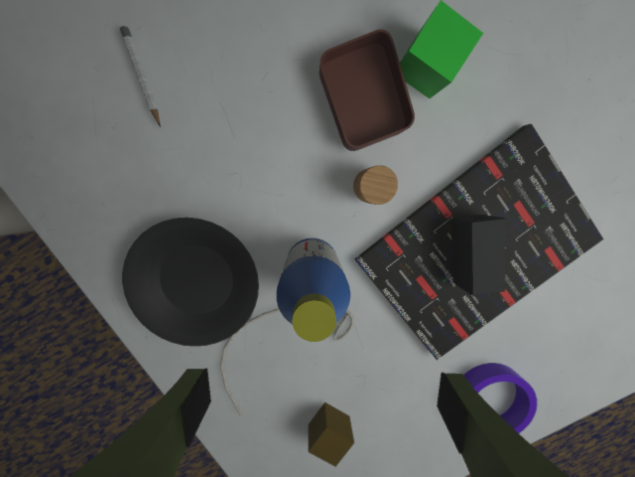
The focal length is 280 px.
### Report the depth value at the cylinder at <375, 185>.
Roughly 27.9 centimeters

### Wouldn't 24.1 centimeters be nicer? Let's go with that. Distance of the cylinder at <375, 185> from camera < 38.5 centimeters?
Yes

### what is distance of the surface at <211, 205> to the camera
Roughly 32.1 centimeters

